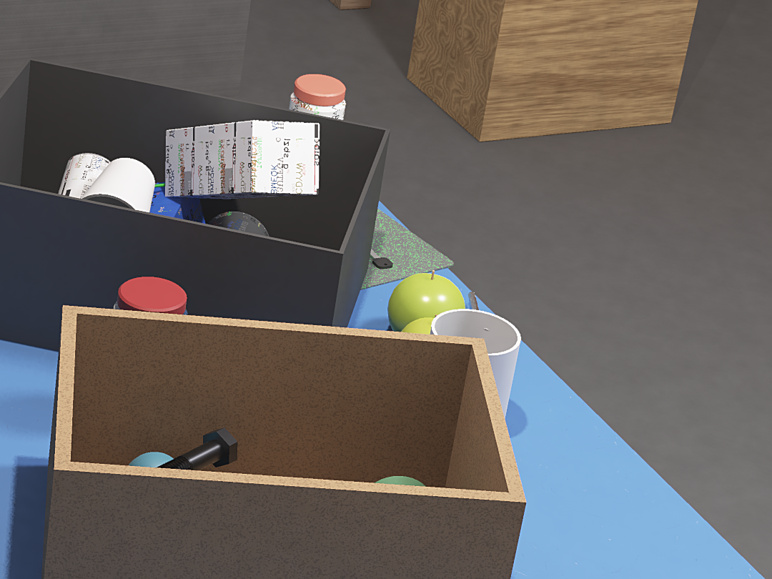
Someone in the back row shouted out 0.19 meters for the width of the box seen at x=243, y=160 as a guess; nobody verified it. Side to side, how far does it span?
approximately 0.08 meters

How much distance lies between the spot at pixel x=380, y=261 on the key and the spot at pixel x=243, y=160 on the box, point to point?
approximately 0.33 meters

